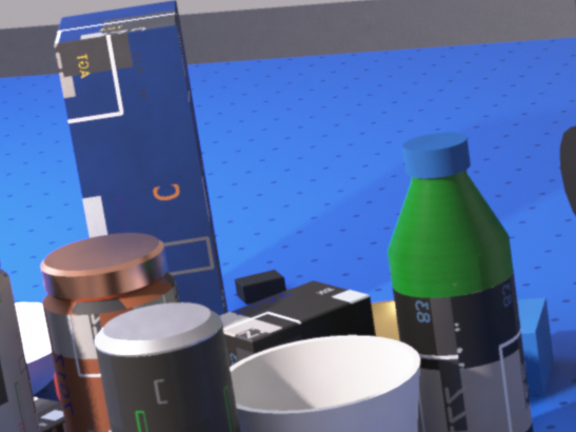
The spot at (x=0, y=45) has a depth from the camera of 5948 millimeters.
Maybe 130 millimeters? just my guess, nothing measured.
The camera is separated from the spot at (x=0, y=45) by 5948 millimeters.
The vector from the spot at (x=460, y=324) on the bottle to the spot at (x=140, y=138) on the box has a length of 273 millimeters.
